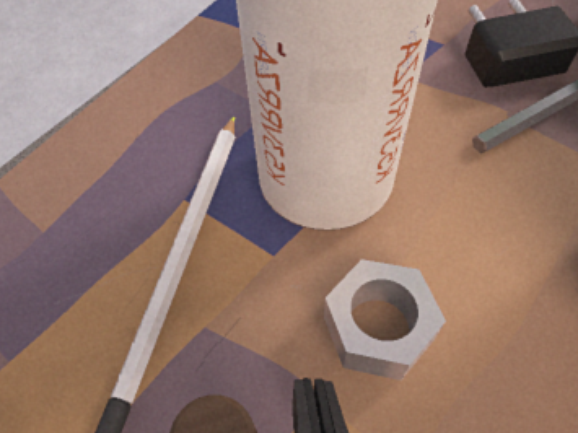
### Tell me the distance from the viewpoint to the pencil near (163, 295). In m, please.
0.179 metres

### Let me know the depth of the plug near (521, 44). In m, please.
0.222 metres

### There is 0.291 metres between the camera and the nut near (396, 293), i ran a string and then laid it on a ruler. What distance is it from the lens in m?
0.291 metres

